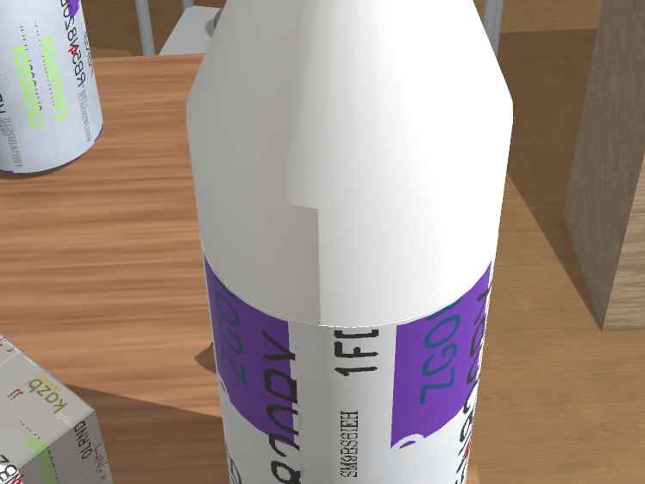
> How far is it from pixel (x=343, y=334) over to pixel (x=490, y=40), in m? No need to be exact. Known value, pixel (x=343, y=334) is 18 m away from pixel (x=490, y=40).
18 m can't be right. It looks like about 1.35 m.
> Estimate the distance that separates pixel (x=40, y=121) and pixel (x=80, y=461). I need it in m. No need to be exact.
0.22 m.
